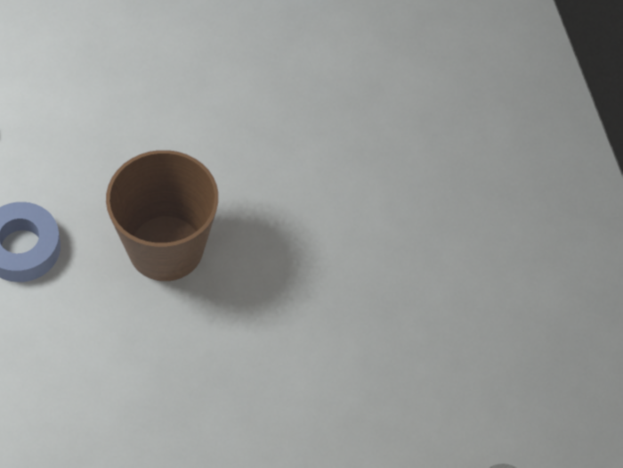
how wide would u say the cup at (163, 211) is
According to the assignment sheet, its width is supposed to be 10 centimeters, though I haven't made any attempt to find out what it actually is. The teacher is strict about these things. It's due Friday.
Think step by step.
Distance ≈ 131.0 cm
Endpoints: (119, 235), (217, 188)
Size in pixels = √((217 - 119)² + (235 - 188)²) = 109 px
Focal length ≈ 1730 px
Physical size = distance · size in pixels / focal length = 131.0 · 109 / 1730 = 8.3 cm
